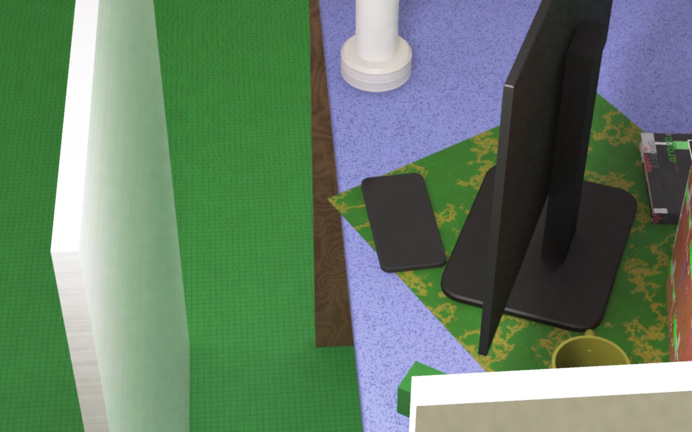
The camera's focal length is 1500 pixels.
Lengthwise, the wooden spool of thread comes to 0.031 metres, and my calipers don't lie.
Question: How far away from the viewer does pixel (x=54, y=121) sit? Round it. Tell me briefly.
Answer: The camera is separated from pixel (x=54, y=121) by 2.9 metres.

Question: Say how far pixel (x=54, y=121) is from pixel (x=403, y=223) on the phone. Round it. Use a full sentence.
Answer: Measured point to point, pixel (x=403, y=223) on the phone and pixel (x=54, y=121) are 1.5 metres apart.

